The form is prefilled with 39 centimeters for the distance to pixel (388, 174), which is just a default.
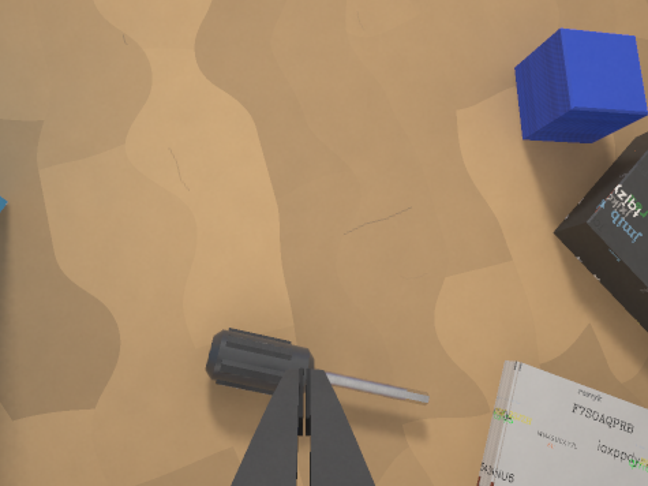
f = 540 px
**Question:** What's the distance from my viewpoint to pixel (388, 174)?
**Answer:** 25.1 centimeters

